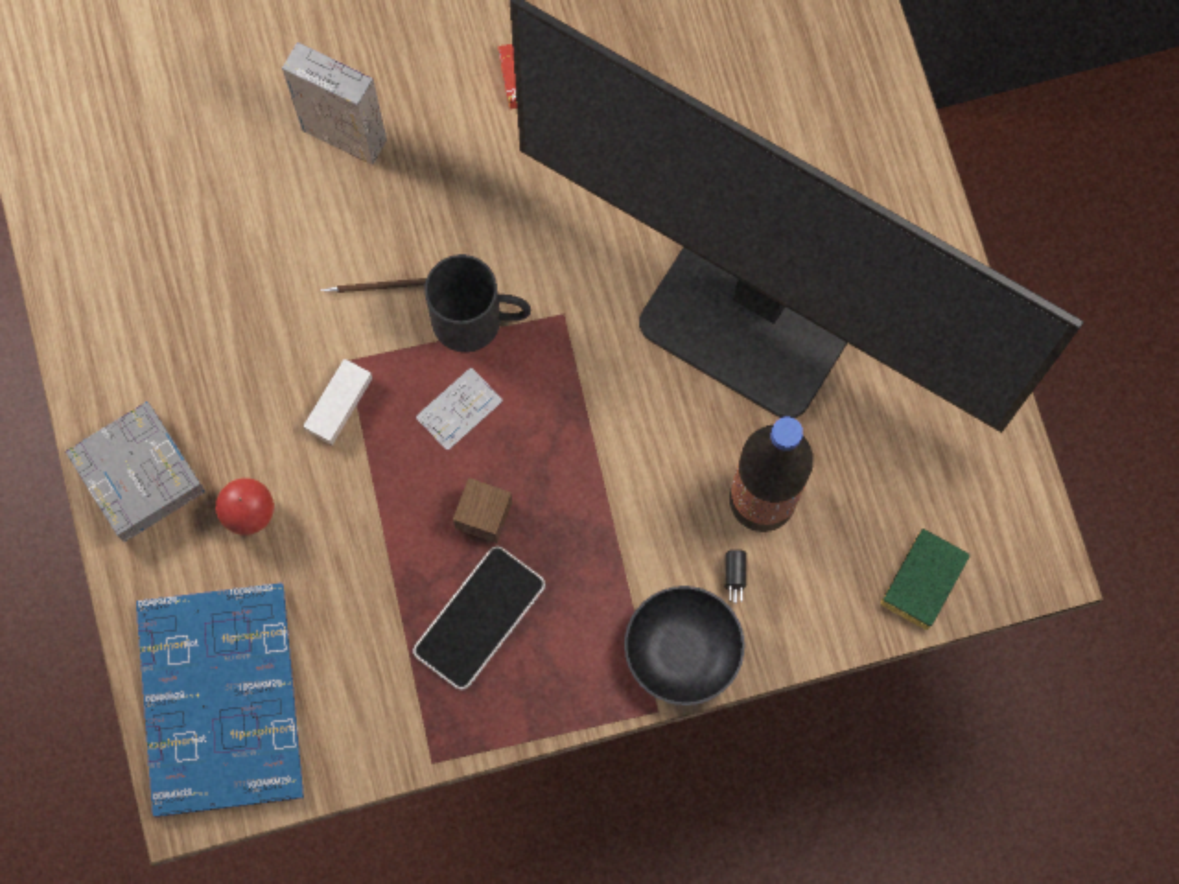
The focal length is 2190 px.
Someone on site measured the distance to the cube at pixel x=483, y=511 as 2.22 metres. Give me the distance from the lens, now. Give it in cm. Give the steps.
Depth = 222.0 cm (from the question)
There's nothing to calculate: the depth is 222.0 cm.
